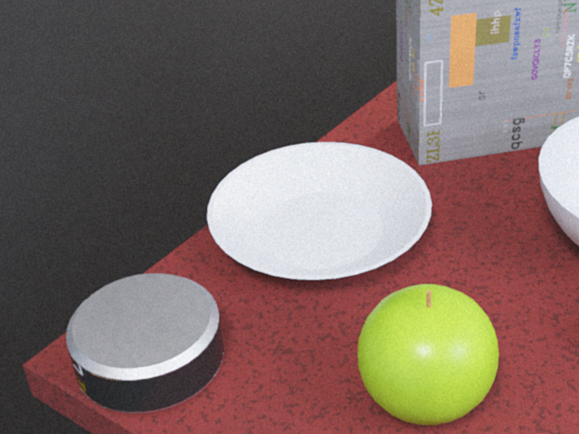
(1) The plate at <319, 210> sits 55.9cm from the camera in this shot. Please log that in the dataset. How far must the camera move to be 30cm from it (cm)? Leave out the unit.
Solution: 25.9
